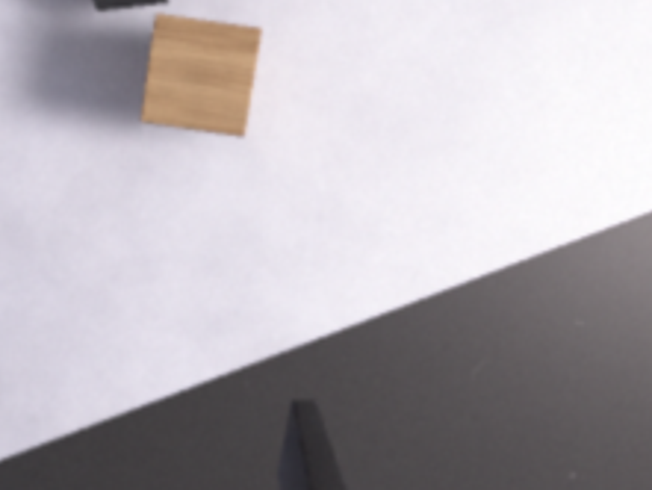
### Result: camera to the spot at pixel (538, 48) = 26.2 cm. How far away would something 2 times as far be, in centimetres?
52.4 cm

